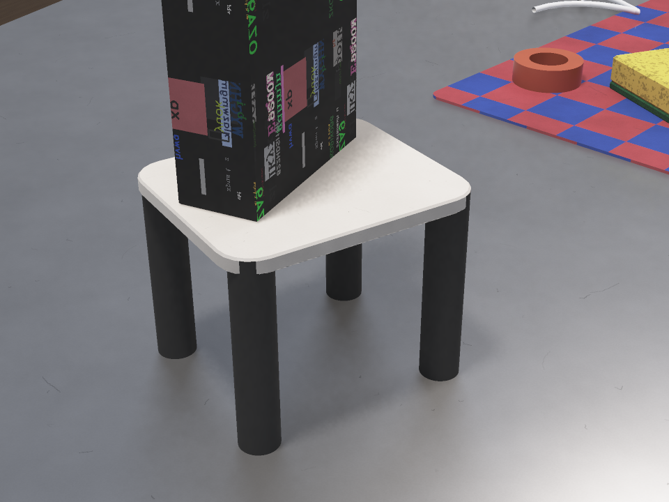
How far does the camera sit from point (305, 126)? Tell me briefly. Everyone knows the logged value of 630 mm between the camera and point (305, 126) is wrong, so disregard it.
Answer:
Around 477 mm.
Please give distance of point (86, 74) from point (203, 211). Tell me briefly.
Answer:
490 mm or so.
